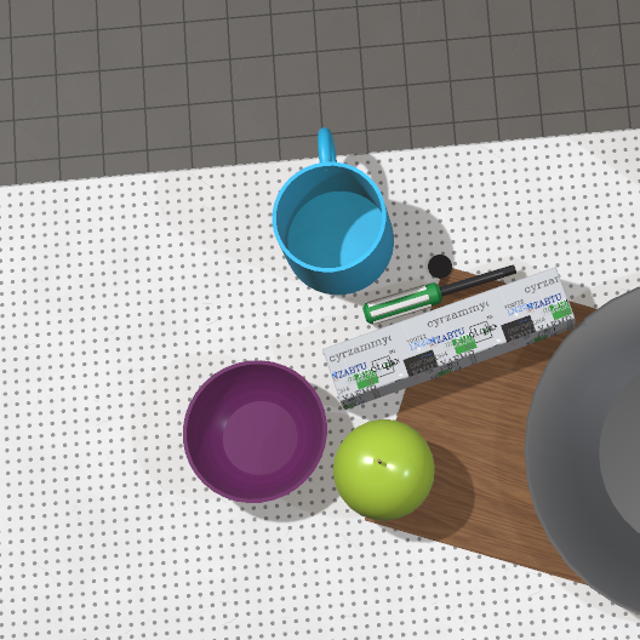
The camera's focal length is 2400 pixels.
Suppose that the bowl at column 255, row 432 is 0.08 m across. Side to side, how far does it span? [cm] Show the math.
True span ≈ 8.0 cm (given)
There's nothing to calculate: the width is 8.0 cm.
